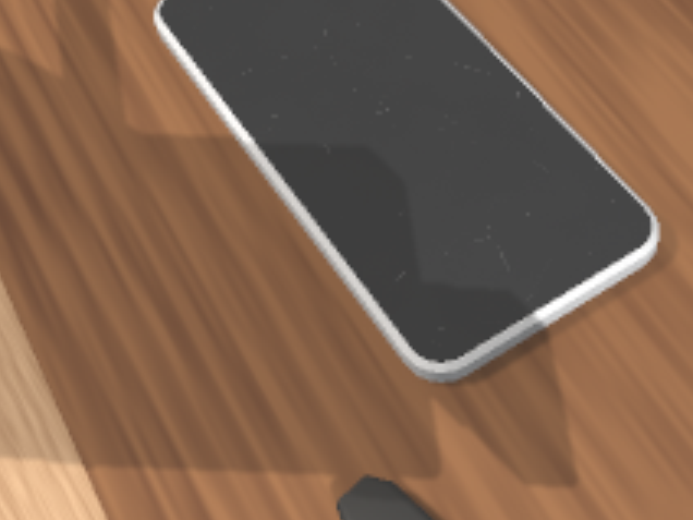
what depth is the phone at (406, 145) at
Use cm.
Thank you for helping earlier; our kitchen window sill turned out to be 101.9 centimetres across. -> 33.1 cm
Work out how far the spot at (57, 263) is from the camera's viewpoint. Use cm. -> 33.1 cm
